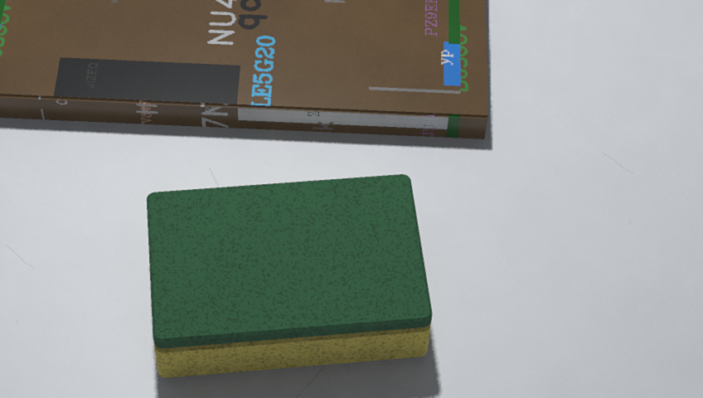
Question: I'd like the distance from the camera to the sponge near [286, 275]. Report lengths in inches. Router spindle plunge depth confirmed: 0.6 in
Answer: It's 21.7 in away.

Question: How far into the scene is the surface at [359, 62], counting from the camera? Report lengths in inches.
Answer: I'd estimate 24.5 in.

